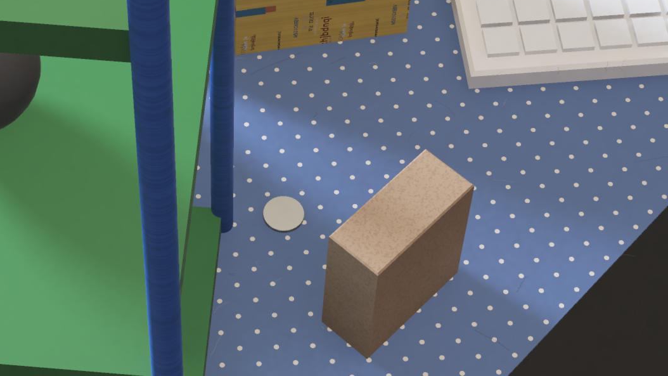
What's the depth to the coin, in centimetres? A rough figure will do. Maybe 88 centimetres.
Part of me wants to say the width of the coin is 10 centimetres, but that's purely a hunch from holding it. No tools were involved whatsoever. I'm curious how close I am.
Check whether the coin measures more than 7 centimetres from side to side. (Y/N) N
